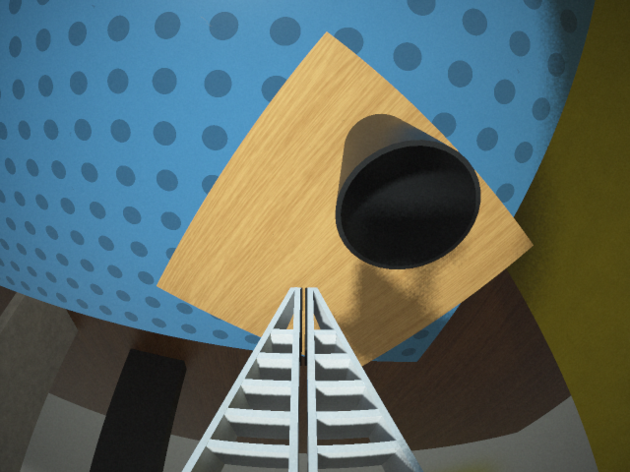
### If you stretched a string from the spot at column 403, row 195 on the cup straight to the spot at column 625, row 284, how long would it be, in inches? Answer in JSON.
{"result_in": 19.6}

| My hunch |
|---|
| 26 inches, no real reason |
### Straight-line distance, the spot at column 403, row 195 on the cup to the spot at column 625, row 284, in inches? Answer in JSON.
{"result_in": 19.6}

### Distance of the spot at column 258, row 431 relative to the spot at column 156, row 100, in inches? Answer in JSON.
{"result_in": 9.3}

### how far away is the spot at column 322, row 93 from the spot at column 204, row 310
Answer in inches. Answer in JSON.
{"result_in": 11.1}

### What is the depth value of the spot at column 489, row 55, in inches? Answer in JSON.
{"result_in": 7.3}

